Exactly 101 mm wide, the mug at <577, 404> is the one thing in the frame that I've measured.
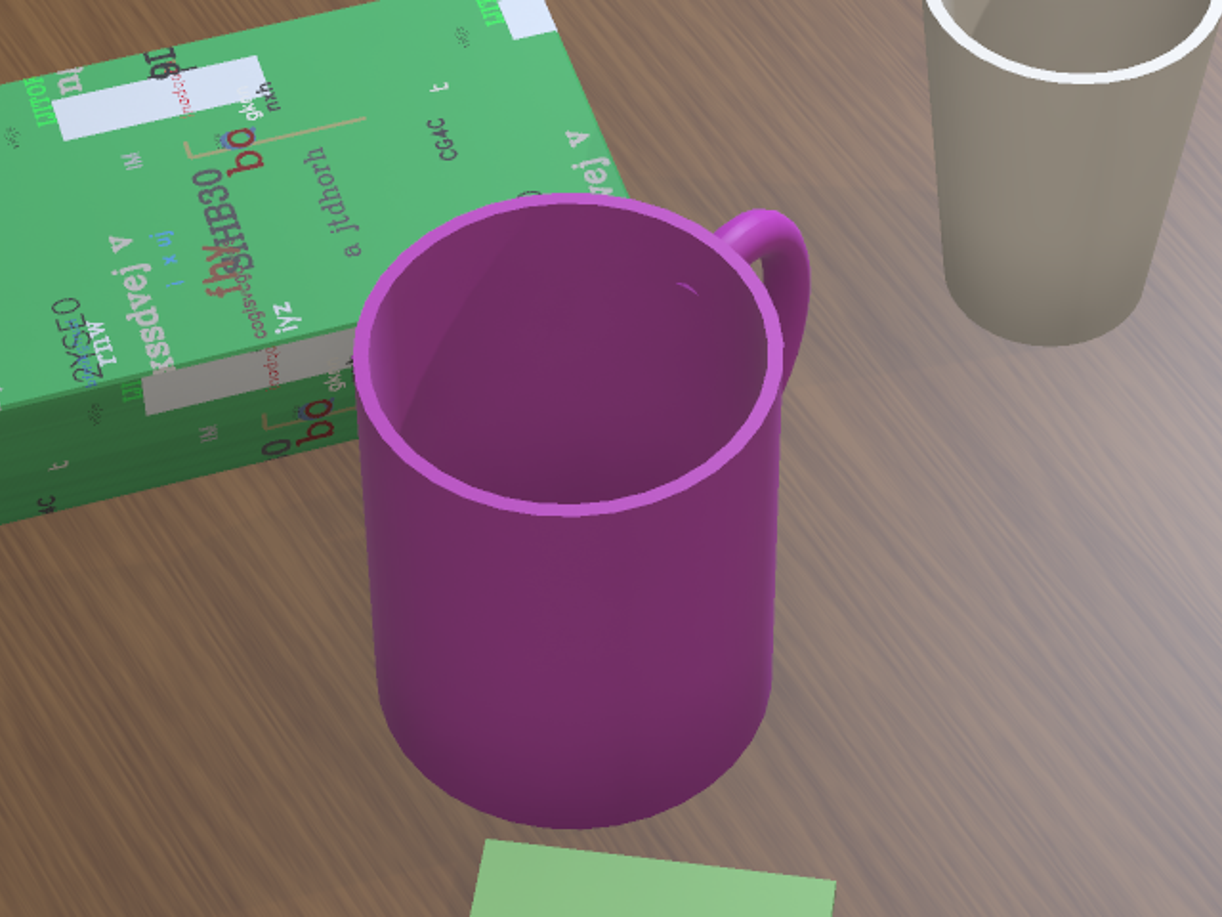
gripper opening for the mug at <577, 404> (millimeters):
101
